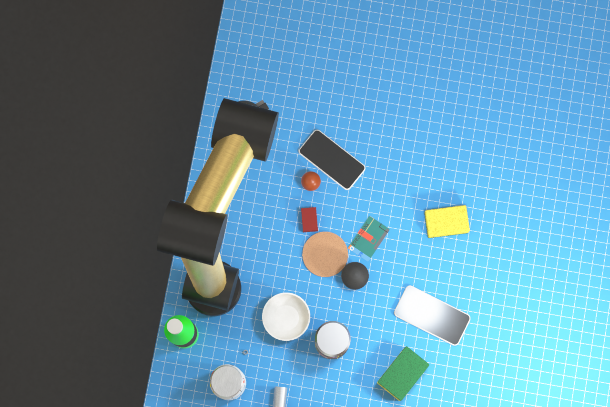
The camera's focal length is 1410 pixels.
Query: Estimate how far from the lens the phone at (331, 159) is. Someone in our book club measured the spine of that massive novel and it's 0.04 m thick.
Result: 3.07 m.
